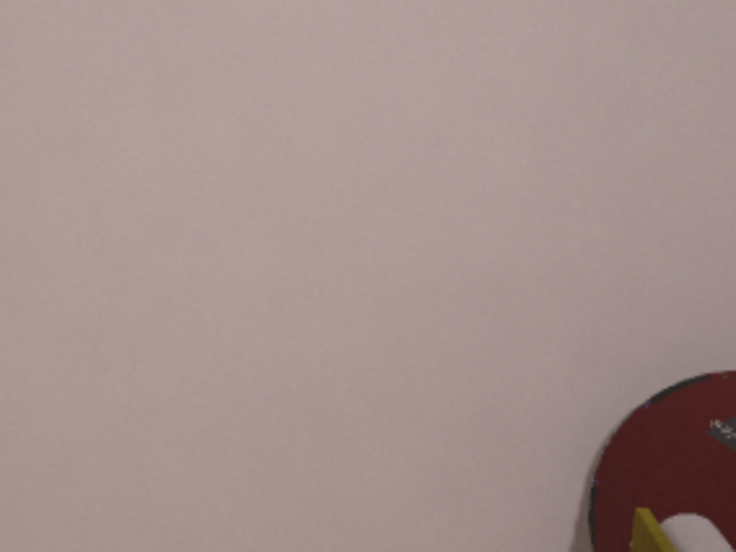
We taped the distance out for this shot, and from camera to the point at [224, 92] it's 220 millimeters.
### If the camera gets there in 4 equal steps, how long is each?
That would be 55 millimeters.

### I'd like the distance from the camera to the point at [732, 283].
Depth: 232 millimeters.

